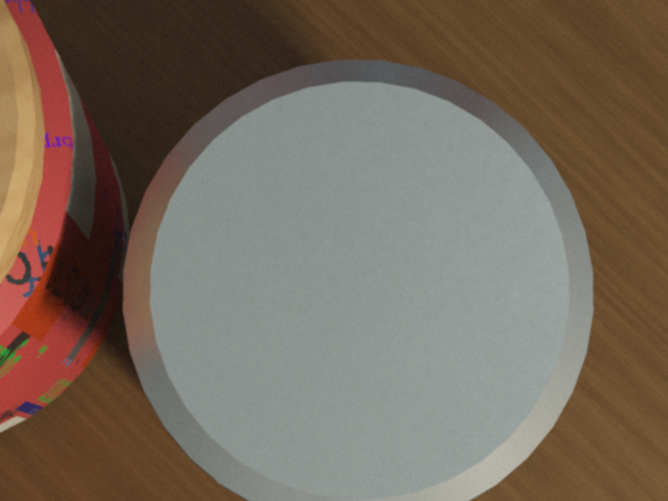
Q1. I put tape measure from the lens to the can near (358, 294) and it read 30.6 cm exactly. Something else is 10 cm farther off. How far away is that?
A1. Going by the figure you gave, it's 40.6 cm.

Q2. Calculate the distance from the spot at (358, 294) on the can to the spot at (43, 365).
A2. It comes to 9.5 cm.

